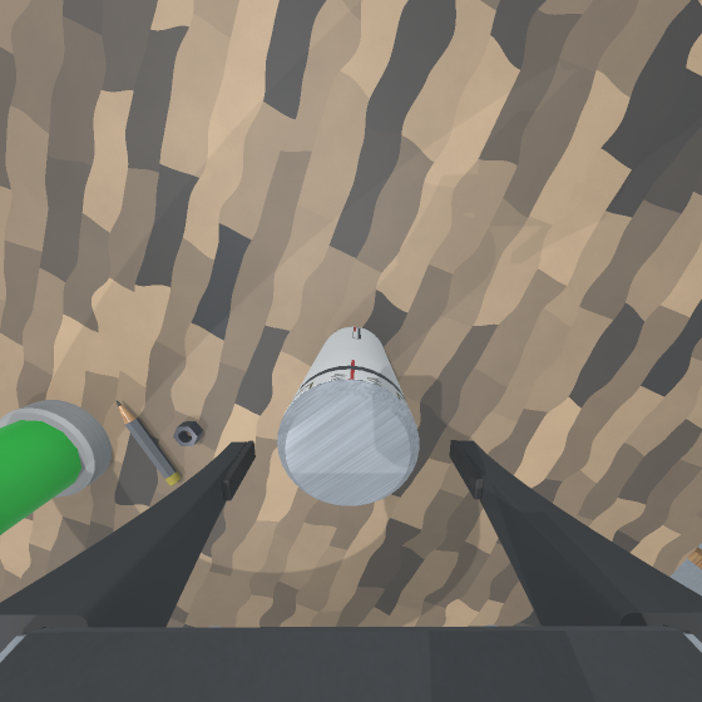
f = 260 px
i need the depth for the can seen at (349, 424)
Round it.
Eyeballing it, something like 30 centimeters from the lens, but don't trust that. about 9 centimeters
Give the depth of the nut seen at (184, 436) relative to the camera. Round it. about 24 centimeters
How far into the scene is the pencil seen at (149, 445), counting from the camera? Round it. about 24 centimeters
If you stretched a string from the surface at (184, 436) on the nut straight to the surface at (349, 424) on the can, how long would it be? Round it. about 22 centimeters
